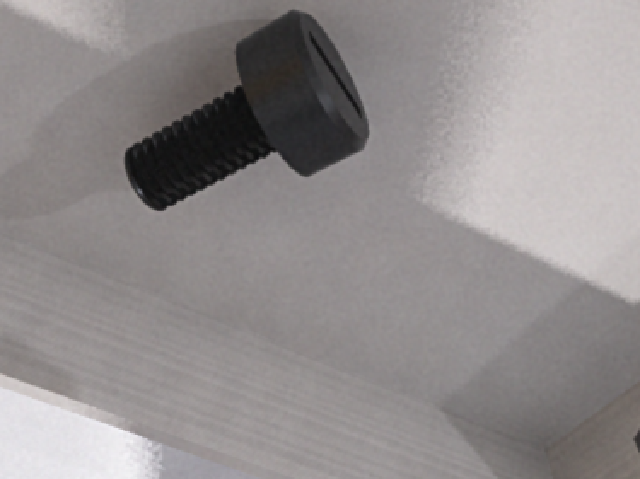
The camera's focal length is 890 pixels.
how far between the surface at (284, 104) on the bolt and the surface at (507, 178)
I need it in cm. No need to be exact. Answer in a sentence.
A straight line from the surface at (284, 104) on the bolt to the surface at (507, 178) would be 7 centimetres long.
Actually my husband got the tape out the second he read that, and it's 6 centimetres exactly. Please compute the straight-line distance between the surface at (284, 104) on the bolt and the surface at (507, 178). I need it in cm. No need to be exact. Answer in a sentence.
Between the surface at (284, 104) on the bolt and the surface at (507, 178), the distance is 6 centimetres.
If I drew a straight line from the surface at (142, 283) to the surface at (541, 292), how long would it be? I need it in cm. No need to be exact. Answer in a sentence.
The segment joining the surface at (142, 283) and the surface at (541, 292) has a length of 9 centimetres.
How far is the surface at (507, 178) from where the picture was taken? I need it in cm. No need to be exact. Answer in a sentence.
The depth at the surface at (507, 178) is 18 centimetres.
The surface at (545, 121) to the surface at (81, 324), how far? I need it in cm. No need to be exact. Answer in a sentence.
Taking depth into account, the surface at (545, 121) and the surface at (81, 324) are 10 centimetres apart.
